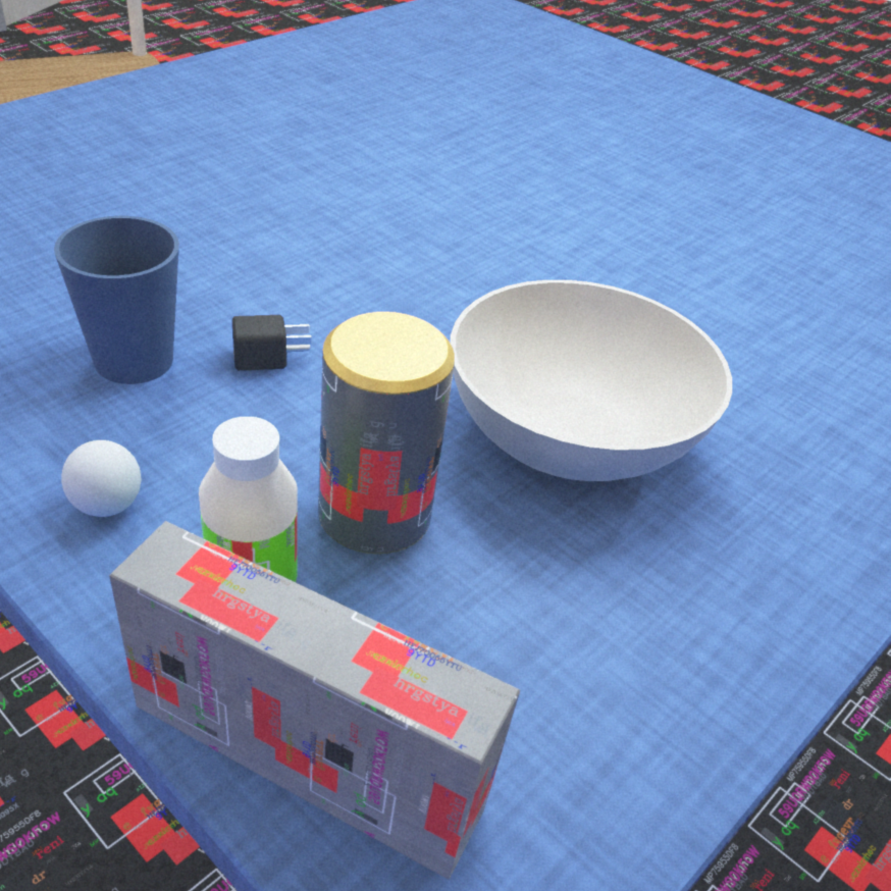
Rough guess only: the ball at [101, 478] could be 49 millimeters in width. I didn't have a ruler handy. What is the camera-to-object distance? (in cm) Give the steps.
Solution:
Real span ≈ 4.1 cm
Opposite edges: (61, 478), (140, 478)
Span in pixels = 140 − 61 = 79 px
Focal length ≈ 940 px
Distance from the camera = focal length × real span / span in pixels = 940 × 4.1 / 79 = 48.8 cm
